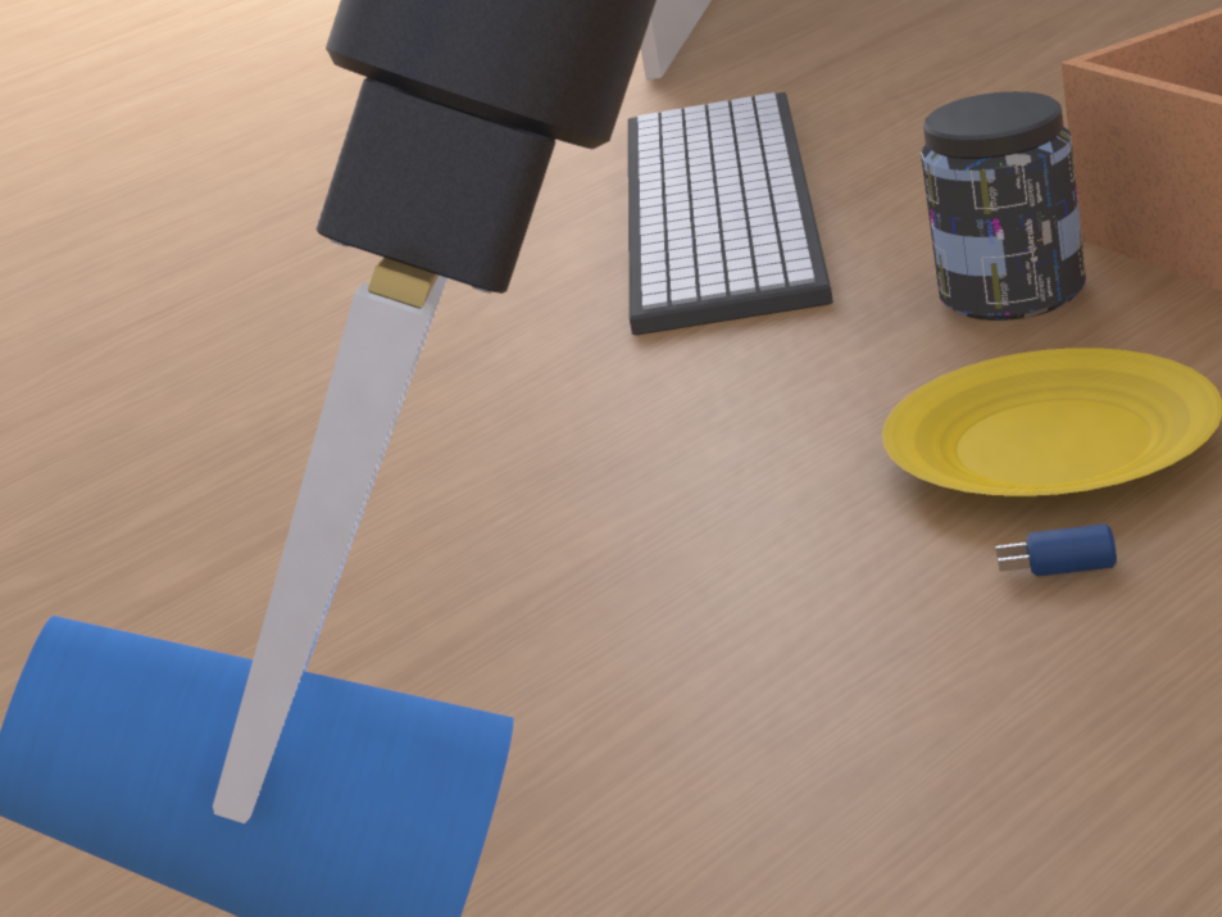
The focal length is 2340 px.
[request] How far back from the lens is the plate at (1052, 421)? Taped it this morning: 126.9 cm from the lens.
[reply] 126.9 cm
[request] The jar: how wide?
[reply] 8.7 cm
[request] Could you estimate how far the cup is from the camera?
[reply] 52.7 cm
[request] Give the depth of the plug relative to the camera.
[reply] 111.5 cm
